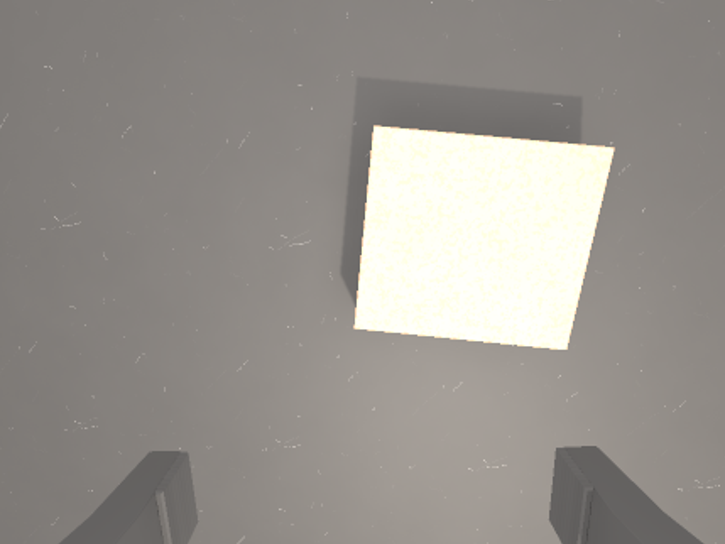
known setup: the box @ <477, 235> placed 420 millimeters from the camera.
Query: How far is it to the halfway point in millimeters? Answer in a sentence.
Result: That comes to 210 millimeters.
